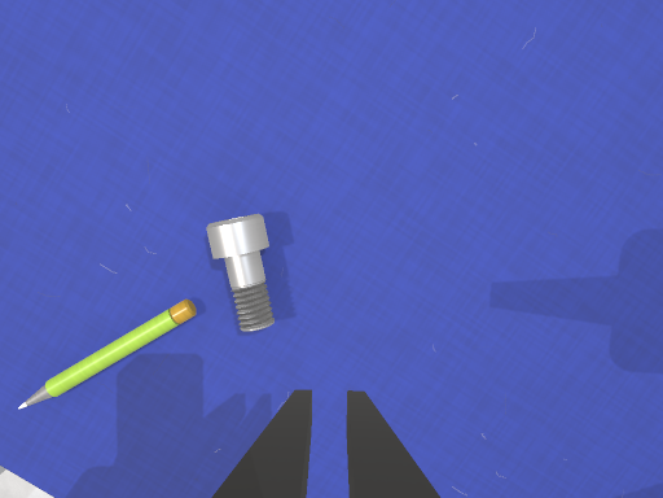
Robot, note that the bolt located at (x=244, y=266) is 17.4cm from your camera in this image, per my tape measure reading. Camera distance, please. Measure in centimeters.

17.4

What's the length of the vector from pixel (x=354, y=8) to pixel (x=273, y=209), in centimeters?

7.9

